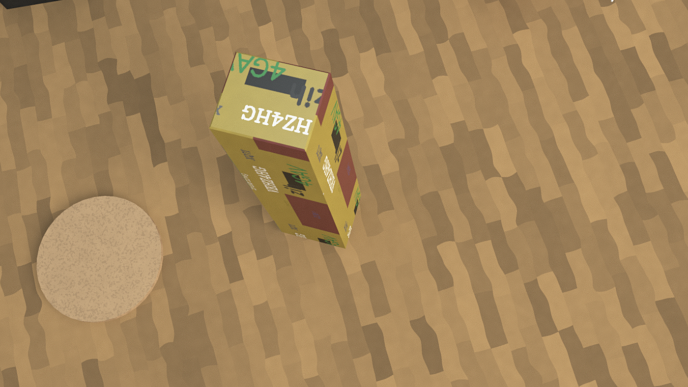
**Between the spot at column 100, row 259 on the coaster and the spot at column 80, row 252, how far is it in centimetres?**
The distance is about 1.5 cm.

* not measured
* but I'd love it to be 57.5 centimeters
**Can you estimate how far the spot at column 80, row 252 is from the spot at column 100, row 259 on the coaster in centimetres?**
Around 1.5 cm, point to point.

